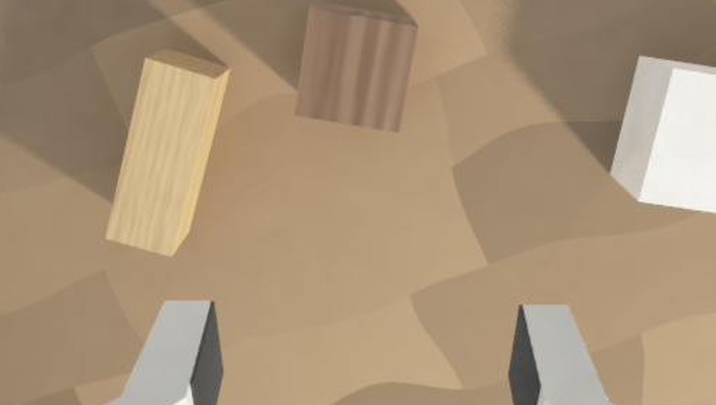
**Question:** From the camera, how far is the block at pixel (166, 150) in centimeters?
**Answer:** 24.5 cm

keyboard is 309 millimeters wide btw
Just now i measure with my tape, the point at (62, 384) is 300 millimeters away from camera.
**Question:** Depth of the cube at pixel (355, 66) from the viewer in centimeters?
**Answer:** 22.8 cm

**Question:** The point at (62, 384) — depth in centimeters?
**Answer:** 30 cm

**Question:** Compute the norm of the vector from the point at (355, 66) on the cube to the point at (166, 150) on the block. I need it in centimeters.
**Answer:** 6.7 cm

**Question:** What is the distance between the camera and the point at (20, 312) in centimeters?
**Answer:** 29.1 cm

